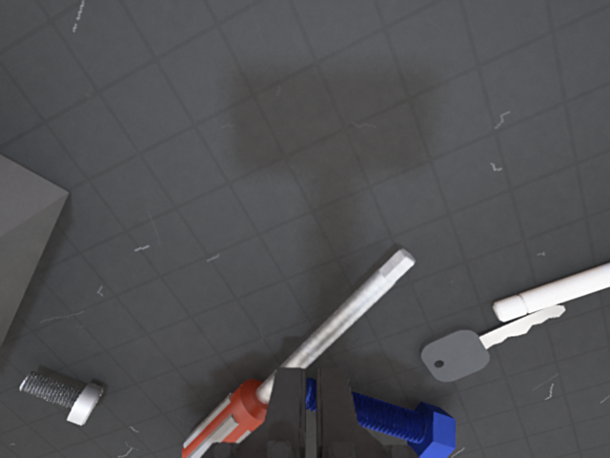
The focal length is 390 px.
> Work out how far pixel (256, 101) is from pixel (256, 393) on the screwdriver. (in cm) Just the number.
10.8
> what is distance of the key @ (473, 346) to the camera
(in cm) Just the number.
15.2
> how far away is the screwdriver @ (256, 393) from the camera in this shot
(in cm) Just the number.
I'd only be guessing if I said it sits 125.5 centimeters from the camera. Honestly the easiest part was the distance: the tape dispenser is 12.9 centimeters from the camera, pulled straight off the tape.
15.3
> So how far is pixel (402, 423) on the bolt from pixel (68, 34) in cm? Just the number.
17.4
